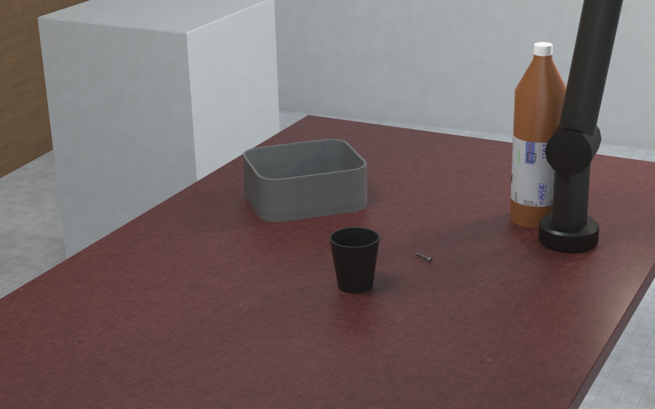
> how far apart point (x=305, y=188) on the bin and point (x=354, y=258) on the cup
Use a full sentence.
The distance from point (x=305, y=188) on the bin to point (x=354, y=258) on the cup is 32cm.
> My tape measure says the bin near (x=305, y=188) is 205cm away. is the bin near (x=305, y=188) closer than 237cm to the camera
yep
